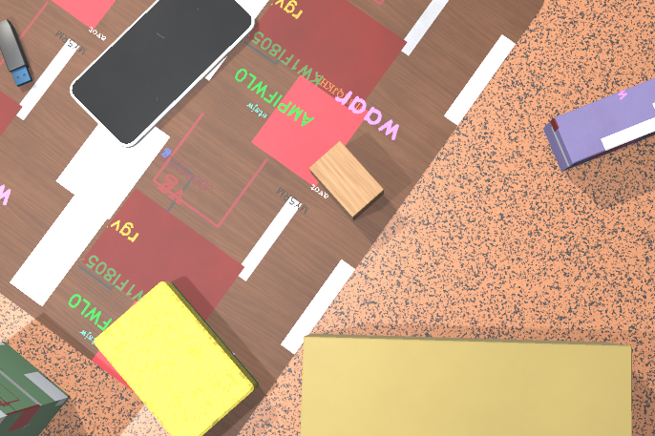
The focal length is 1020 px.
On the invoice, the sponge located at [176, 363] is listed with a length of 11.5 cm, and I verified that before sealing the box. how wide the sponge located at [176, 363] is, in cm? ~7.8 cm
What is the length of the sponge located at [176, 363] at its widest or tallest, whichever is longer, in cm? 11.5 cm
